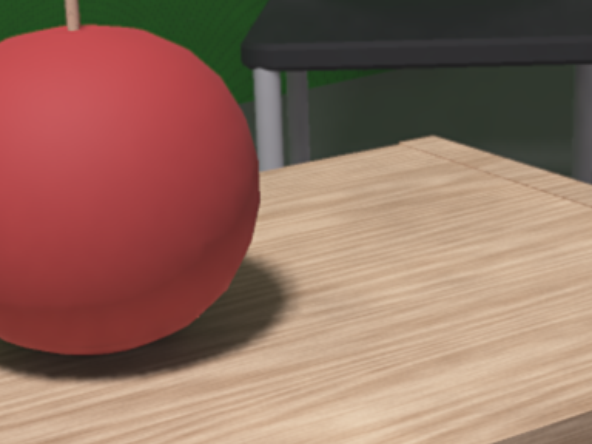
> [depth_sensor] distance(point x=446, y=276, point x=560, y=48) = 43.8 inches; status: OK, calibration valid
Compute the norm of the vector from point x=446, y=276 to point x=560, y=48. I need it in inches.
43.8 inches
